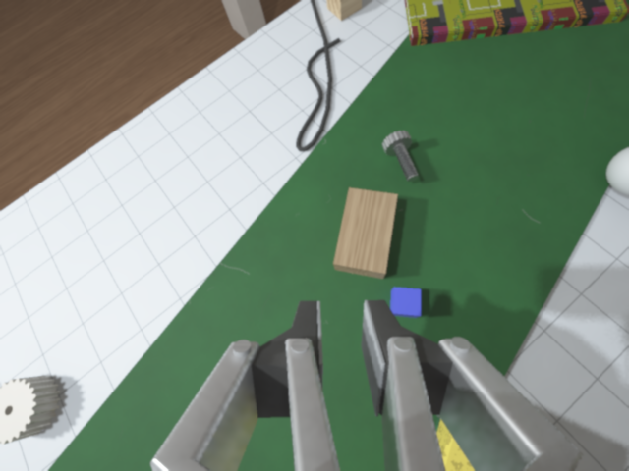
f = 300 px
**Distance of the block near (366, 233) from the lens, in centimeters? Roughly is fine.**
23 centimetres

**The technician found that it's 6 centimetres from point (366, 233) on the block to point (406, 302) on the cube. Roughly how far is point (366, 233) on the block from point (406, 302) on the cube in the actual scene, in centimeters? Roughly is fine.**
6 centimetres

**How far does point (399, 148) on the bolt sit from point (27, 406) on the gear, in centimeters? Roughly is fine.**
36 centimetres

